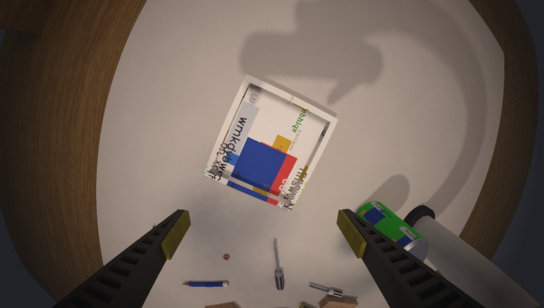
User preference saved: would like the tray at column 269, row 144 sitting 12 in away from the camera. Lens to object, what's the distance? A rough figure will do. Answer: 10 in or so.
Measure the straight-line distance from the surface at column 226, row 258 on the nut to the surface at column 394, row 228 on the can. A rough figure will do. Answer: Somewhere around 10 in.
